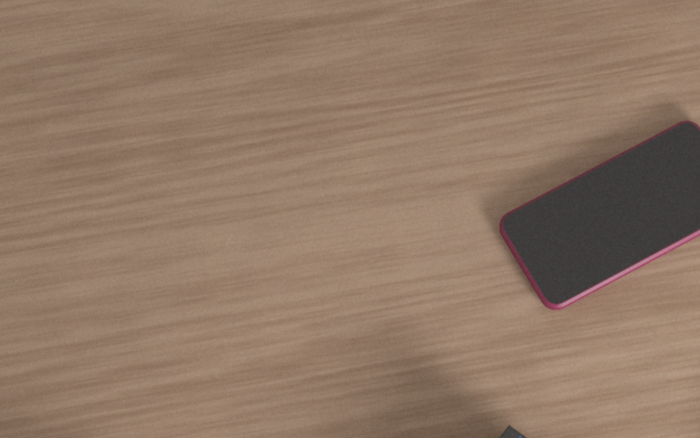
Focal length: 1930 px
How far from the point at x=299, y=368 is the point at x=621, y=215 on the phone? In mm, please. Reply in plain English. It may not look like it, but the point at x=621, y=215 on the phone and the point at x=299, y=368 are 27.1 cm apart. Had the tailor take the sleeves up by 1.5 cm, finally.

You said it's 271 mm.

